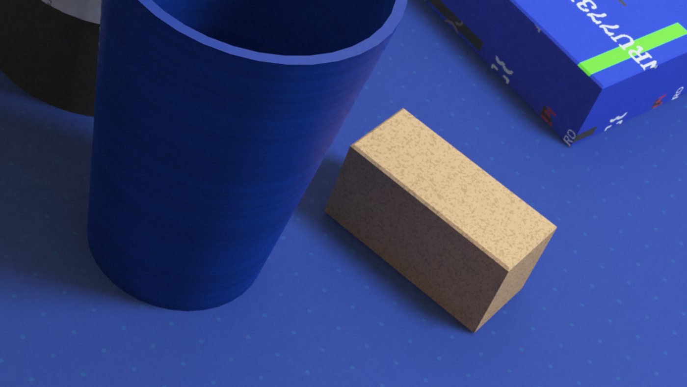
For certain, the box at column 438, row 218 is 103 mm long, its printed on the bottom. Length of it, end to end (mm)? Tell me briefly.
103 mm end to end.

